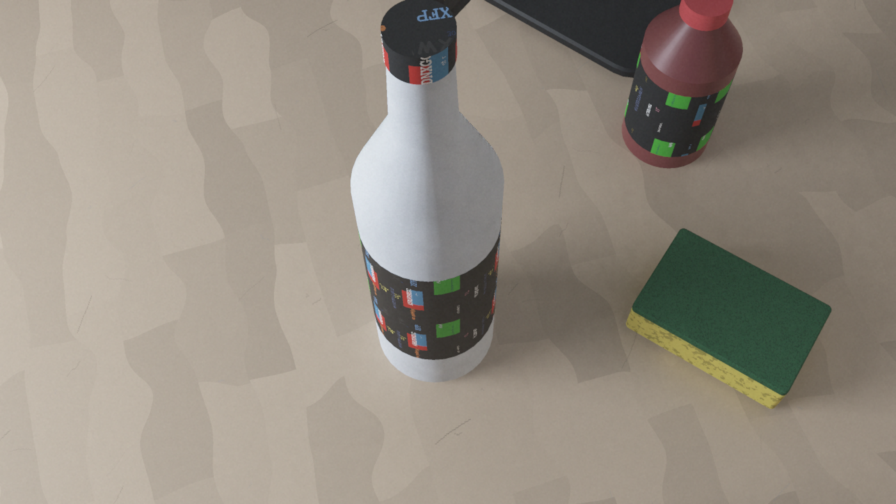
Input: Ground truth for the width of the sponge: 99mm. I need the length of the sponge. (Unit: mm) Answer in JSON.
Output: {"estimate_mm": 140}
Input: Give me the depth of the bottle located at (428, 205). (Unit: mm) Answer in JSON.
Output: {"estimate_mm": 603}
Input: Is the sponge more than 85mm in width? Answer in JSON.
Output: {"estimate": true}
